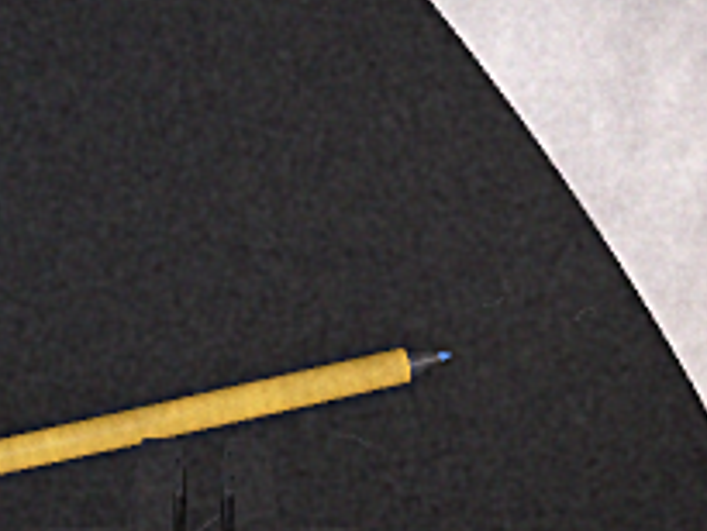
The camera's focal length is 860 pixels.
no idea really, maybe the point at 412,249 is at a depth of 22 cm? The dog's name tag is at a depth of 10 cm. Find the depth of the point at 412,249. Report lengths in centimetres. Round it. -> Looks like 25 cm.
